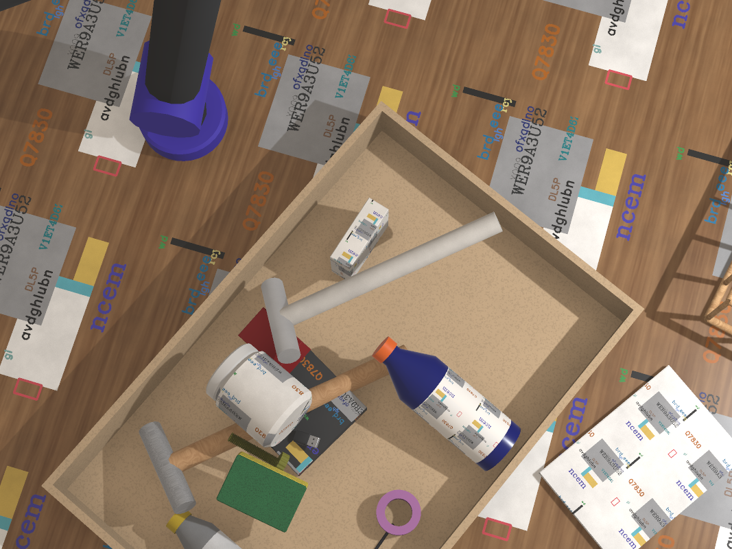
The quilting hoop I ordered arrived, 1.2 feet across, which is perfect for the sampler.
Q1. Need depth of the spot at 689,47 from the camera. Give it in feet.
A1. 5.6

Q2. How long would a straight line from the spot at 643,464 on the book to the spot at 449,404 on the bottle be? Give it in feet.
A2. 0.8

